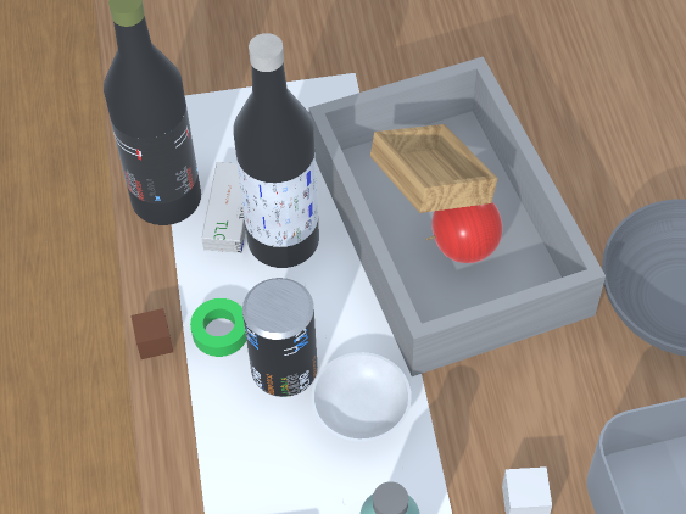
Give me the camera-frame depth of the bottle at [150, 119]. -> about 4.4 feet
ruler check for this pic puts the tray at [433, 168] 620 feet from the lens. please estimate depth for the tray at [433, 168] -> It looks closer to 4.7 feet, so I'd double-check that 620 feet.
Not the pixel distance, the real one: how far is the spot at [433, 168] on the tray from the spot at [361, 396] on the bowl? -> about 0.8 feet
